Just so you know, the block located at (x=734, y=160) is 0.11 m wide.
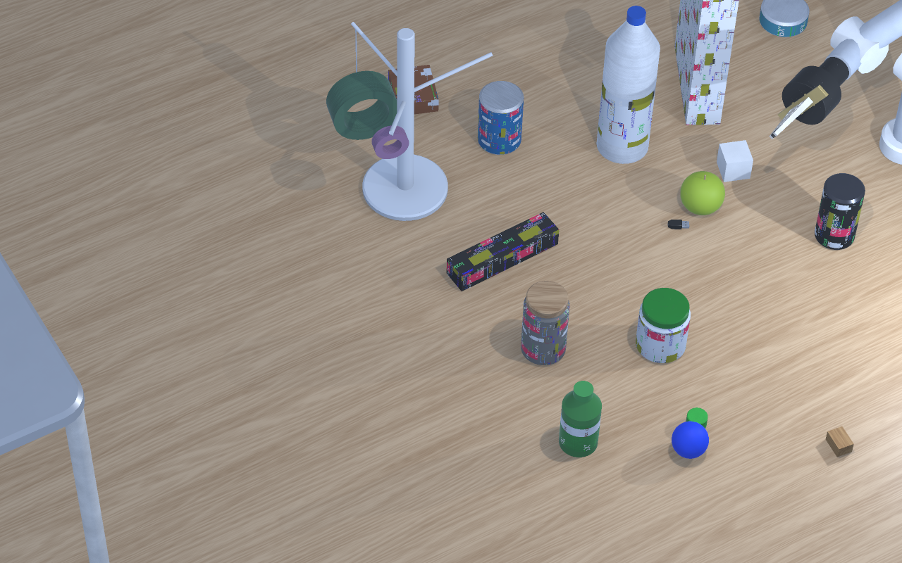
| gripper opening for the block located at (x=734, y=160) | 0.11 m |
